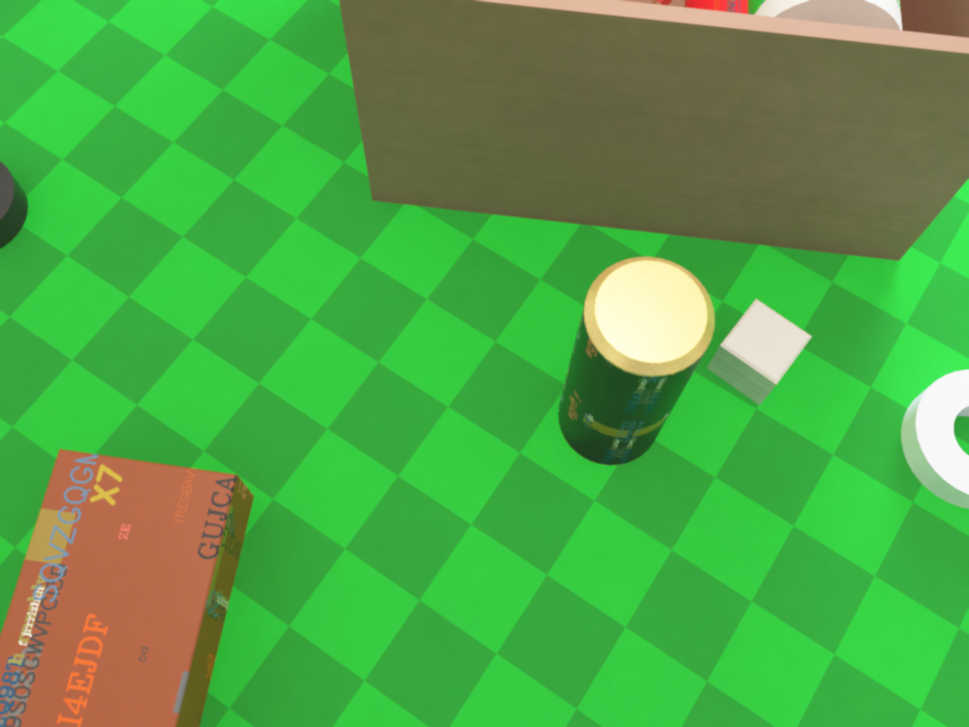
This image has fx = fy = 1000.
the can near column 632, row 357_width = 5.2cm
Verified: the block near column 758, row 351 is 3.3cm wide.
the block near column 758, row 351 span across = 3.3cm
